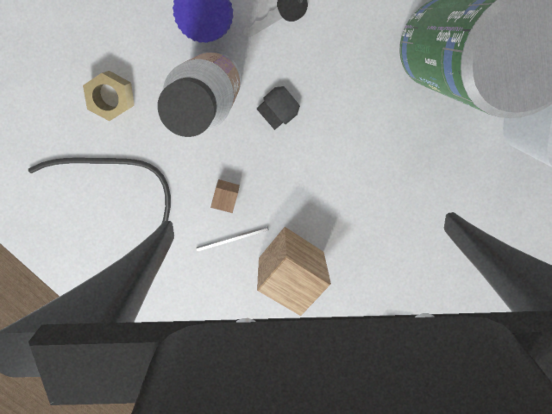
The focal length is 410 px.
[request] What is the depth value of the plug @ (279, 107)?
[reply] 32.9 centimeters
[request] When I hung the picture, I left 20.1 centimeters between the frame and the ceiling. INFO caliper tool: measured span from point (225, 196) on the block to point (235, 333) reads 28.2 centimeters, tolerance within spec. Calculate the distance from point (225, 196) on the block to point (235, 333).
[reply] 28.2 centimeters
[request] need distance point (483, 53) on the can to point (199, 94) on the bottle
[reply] 14.7 centimeters
